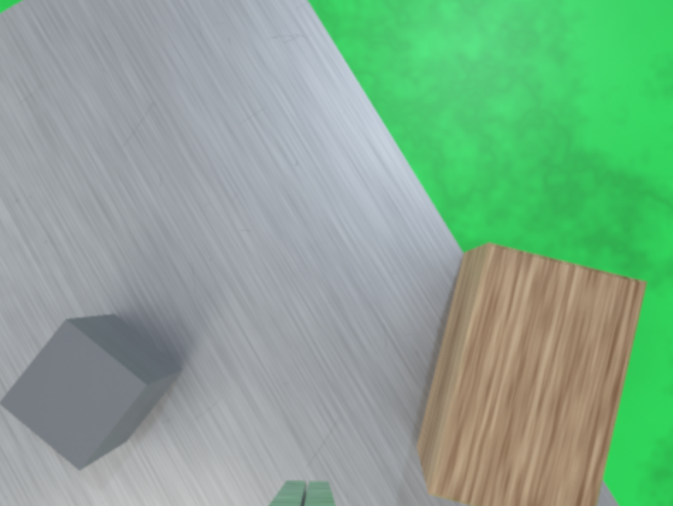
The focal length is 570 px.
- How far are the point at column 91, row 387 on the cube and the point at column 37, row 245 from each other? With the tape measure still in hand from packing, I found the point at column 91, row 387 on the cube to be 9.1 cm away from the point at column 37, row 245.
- That's given as 9.1 cm.
